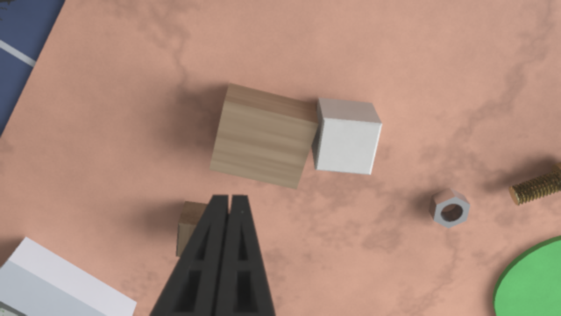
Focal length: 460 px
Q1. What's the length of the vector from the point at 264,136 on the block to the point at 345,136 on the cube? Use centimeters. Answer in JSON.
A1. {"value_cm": 3.9}

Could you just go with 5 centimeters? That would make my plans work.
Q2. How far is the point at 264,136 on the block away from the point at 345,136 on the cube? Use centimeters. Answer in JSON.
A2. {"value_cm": 3.9}

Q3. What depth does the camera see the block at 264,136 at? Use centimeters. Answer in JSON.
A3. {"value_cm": 22.4}

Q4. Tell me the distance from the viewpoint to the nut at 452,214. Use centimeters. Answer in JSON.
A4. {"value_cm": 27.2}

